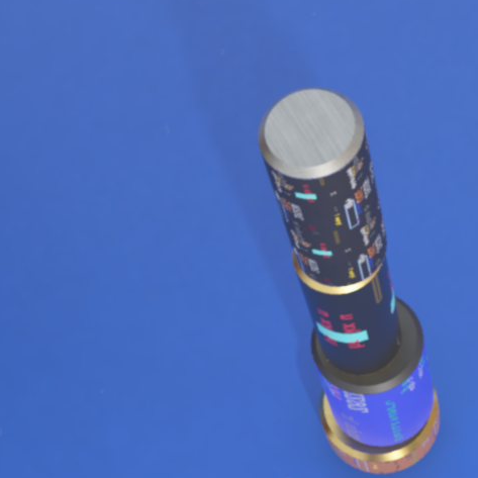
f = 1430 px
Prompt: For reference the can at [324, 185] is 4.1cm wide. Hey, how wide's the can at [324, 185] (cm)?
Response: 4.1cm.

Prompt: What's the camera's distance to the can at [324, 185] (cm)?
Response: Around 55.7cm.

